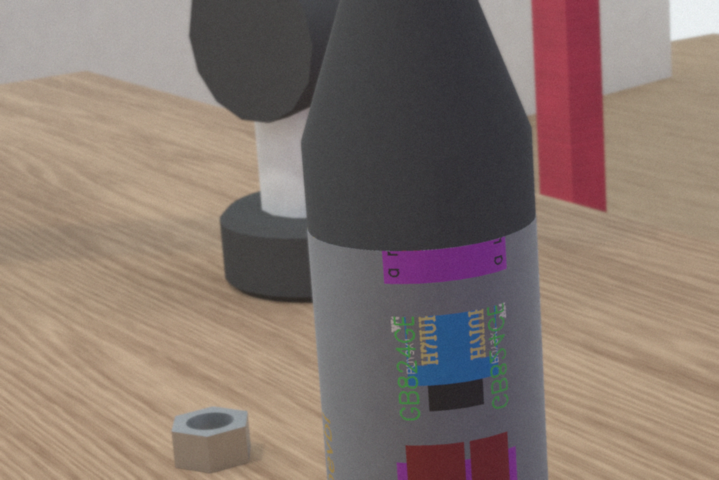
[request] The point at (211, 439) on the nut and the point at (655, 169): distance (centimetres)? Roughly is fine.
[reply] 416
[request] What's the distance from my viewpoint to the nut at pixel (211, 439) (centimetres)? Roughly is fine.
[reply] 61
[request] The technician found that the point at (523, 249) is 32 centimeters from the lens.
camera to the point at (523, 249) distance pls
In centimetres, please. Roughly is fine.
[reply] 32
